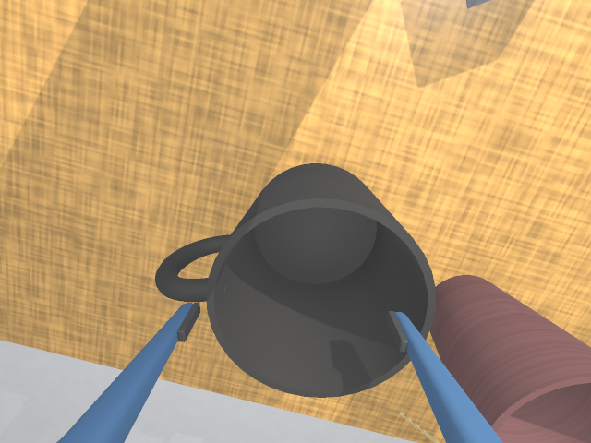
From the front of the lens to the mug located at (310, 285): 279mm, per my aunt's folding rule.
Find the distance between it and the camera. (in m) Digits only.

0.279

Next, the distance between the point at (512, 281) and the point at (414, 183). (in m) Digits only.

0.132

